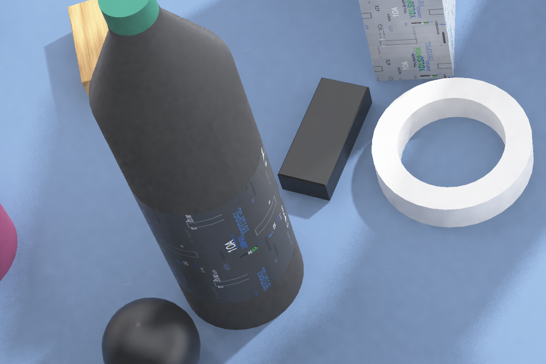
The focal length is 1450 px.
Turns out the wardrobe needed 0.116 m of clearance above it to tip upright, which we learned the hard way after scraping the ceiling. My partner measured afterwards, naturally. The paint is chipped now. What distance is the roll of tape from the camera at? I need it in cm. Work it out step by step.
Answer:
True size ≈ 11.0 cm
Edges: (373, 158), (532, 146)
Size in pixels = √((532 − 373)² + (158 − 146)²) = 159 px
Depth = focal length × true size / size in pixels = 1450 × 11.0 / 159 = 100.3 cm
